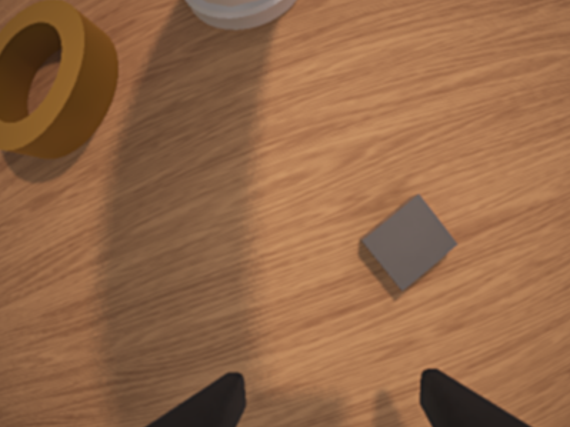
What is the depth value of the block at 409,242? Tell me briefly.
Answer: It's roughly 21.3 centimeters from the lens.
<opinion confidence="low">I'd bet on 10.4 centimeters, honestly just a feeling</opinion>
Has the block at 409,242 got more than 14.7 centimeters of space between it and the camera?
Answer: yes
